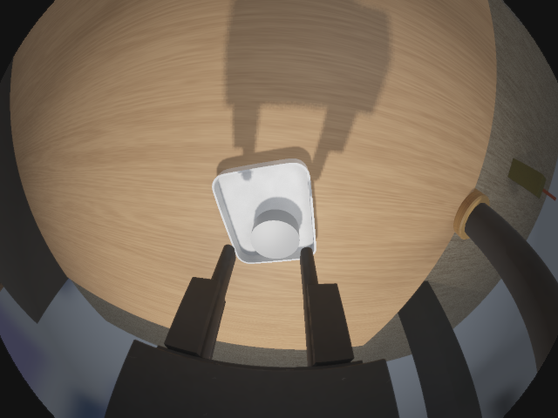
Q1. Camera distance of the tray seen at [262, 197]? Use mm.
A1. 218 millimetres.

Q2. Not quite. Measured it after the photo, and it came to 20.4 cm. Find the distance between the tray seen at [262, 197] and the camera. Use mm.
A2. 204 millimetres.

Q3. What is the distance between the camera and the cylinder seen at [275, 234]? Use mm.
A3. 200 millimetres.

